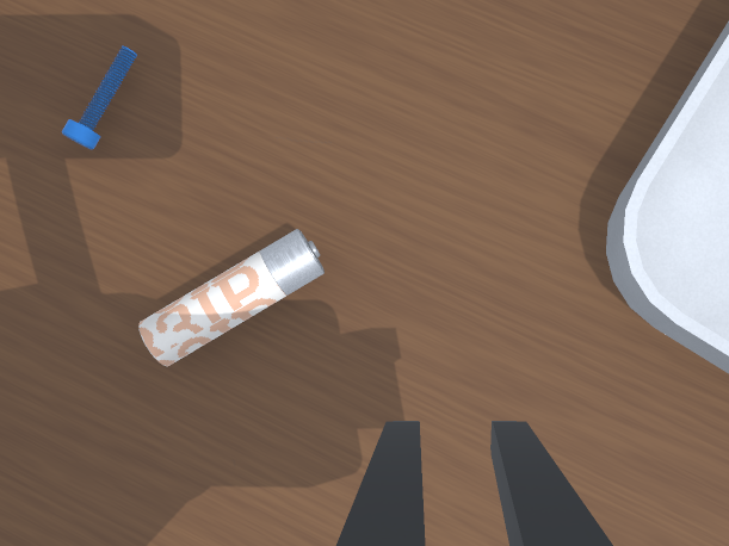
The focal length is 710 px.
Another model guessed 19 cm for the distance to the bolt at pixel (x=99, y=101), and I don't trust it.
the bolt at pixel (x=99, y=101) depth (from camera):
21 cm
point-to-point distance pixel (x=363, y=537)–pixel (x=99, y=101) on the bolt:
15 cm
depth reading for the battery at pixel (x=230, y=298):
19 cm
